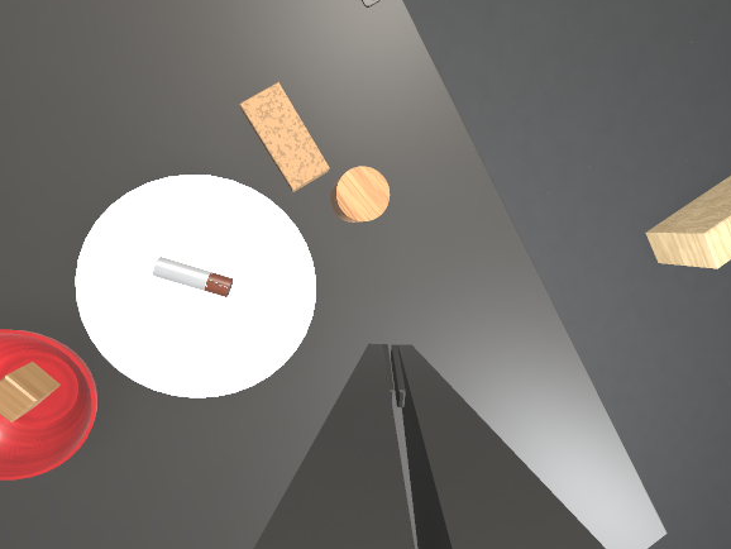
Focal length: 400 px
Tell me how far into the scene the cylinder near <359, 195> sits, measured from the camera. 0.338 m
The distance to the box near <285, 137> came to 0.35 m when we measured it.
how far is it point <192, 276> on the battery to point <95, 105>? 0.165 m
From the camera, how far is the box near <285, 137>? 0.35 m
